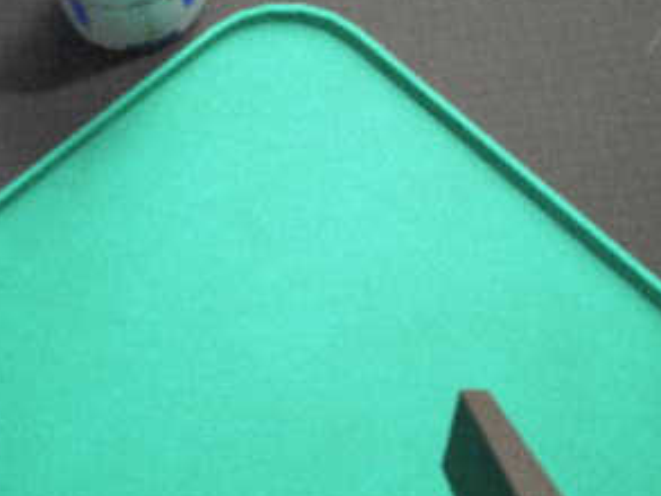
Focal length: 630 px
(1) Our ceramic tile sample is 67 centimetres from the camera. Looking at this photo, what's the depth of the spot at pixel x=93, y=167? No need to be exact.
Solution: 29 centimetres
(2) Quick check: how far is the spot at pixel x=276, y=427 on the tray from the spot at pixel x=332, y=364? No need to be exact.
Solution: 4 centimetres
